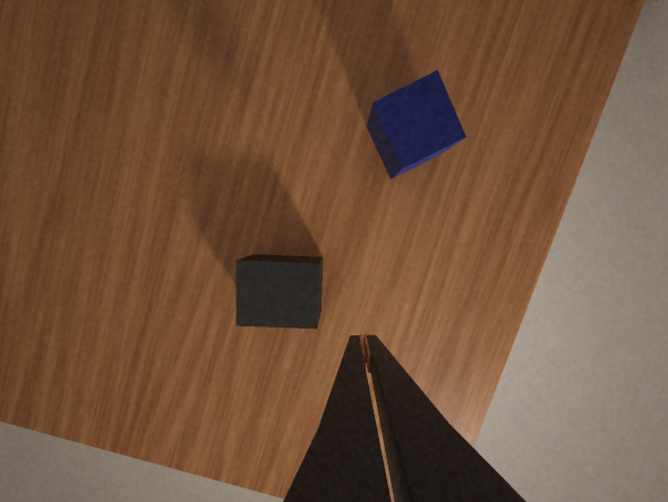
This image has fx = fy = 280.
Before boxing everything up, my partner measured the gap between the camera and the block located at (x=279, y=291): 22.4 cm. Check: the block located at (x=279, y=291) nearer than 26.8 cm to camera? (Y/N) Y
